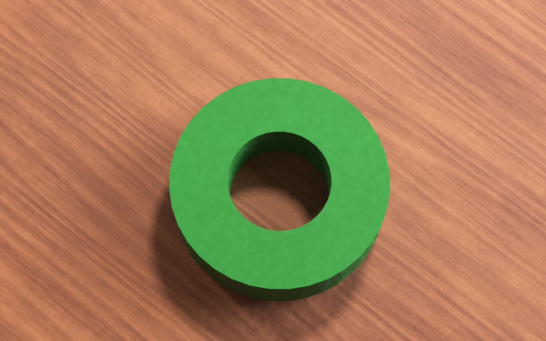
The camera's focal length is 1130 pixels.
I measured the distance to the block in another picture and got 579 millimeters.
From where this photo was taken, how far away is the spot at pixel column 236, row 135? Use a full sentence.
The camera sees the spot at pixel column 236, row 135 at a depth of 353 millimeters.

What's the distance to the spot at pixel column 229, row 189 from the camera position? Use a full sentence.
Measured from the camera, the spot at pixel column 229, row 189 is 365 millimeters away.

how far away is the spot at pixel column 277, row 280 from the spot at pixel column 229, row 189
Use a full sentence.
A string stretched from the spot at pixel column 229, row 189 to the spot at pixel column 277, row 280 would measure 40 millimeters.

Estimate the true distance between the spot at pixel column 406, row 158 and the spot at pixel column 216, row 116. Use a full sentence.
The Euclidean distance from the spot at pixel column 406, row 158 to the spot at pixel column 216, row 116 measures 65 millimeters.

